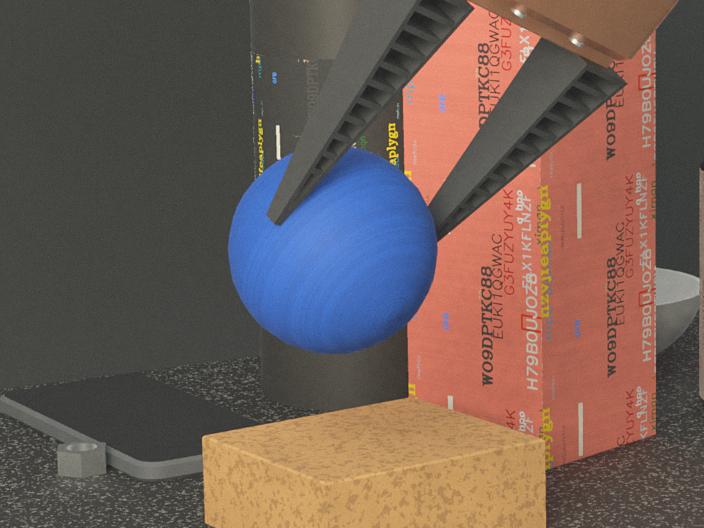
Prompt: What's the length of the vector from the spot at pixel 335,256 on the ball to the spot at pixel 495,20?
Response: 24.6 cm

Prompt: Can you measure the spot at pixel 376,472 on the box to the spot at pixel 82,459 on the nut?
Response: 17.4 cm

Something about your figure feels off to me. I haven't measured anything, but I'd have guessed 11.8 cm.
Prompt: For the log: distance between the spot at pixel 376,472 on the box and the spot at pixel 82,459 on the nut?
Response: 17.4 cm

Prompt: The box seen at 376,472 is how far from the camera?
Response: 91 cm

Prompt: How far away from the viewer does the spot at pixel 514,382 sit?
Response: 103.6 cm

